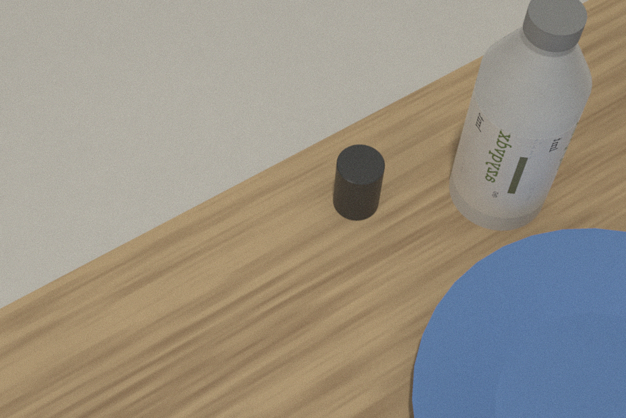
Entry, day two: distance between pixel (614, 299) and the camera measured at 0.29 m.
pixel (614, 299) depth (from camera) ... 0.29 m
